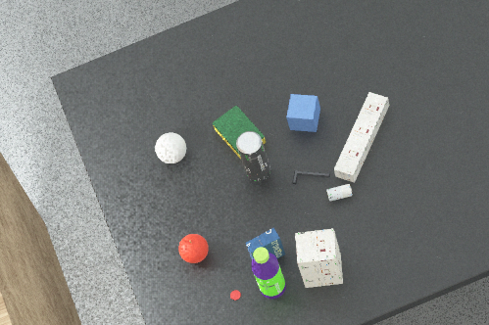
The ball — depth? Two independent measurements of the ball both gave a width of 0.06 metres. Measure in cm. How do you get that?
True size = 6.0 cm (your figure)
Endpoints: (156, 148), (185, 148)
Size in pixels = 185 − 156 = 29 px
Focal length ≈ 1680 px
Depth = focal length × true size / size in pixels = 1680 × 6.0 / 29 = 347.6 cm
